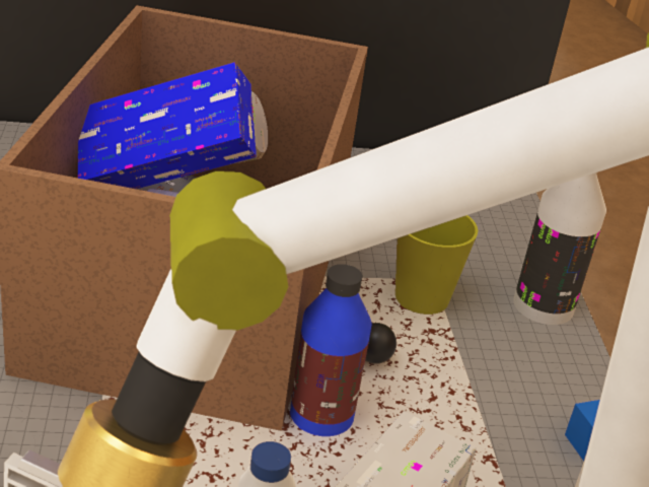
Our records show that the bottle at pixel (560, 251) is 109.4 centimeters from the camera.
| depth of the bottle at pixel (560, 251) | 109.4 centimeters |
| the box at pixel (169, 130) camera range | 99.4 centimeters |
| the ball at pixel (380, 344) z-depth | 102.6 centimeters |
